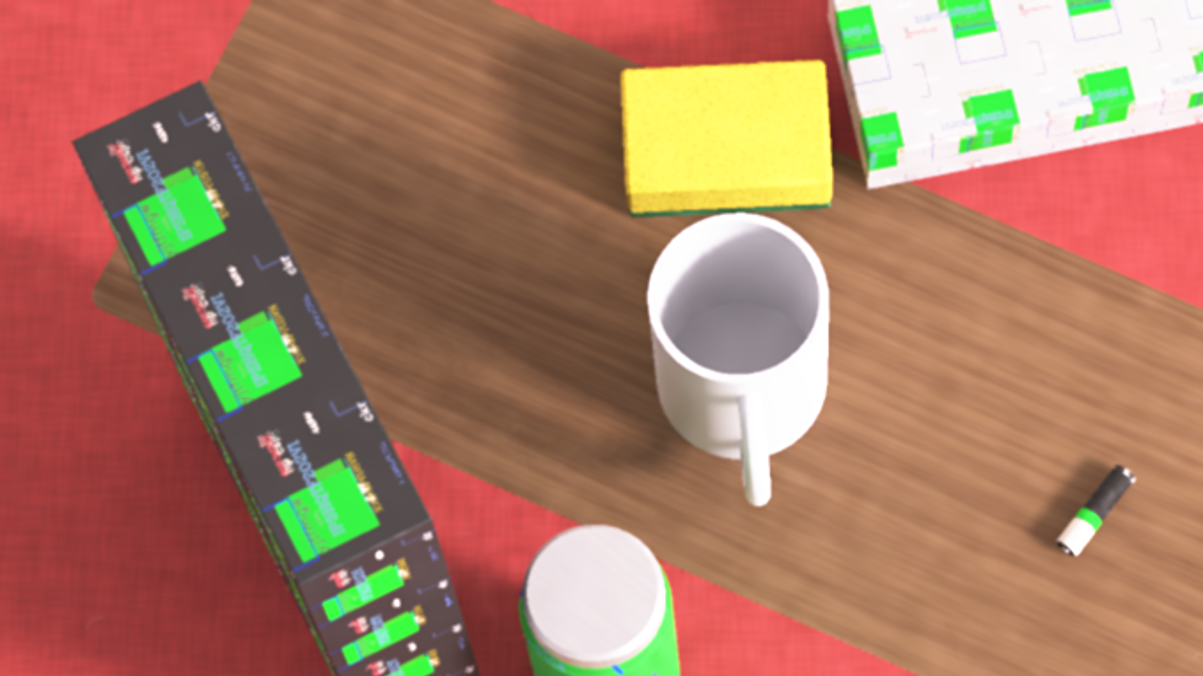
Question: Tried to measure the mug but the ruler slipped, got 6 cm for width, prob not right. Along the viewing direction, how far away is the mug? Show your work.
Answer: True span ≈ 7.2 cm
Edge pixels: (655, 360), (825, 360)
Span in pixels = 825 - 655 = 170 px
Focal length ≈ 3880 px
Depth = focal length × true span / span in pixels = 3880 × 7.2 / 170 = 164.3 cm
